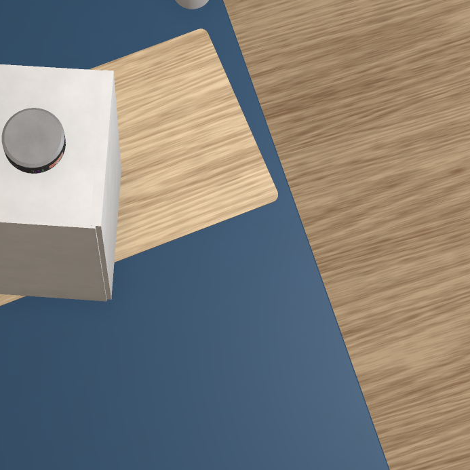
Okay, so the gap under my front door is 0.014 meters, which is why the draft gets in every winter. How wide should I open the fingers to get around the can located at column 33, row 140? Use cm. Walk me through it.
Depth ≈ 194.5 cm
Edge pixels: (3, 148), (63, 133)
Span in pixels = √((63 - 3)² + (148 - 133)²) = 62 px
Focal length ≈ 1450 px
Actual span = depth × span in pixels / focal length = 194.5 × 62 / 1450 = 8.3 cm
